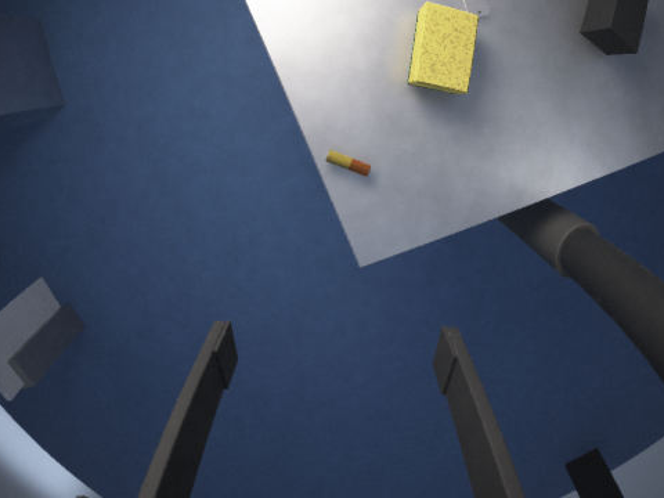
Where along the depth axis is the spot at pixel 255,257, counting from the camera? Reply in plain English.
Looks like 49.8 inches.
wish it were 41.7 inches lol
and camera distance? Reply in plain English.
It's about 49.8 inches away.
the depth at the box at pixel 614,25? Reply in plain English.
That's 8.9 inches.
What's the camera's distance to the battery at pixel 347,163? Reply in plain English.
It's about 14.2 inches away.
